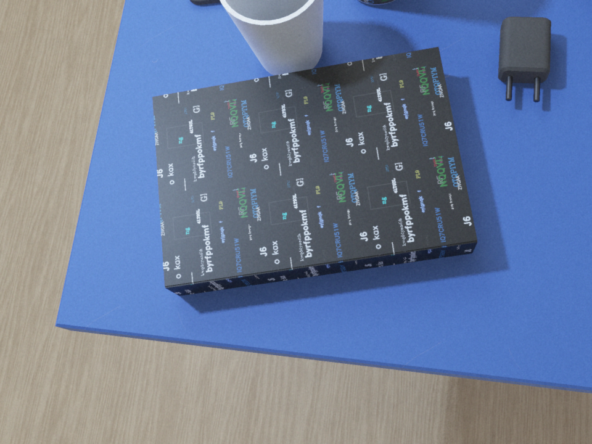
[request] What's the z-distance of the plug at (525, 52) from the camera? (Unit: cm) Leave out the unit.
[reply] 48.8
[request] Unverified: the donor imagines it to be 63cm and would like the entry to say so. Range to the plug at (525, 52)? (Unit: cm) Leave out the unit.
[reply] 48.8
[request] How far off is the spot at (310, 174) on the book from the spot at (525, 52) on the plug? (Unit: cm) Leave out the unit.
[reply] 17.5
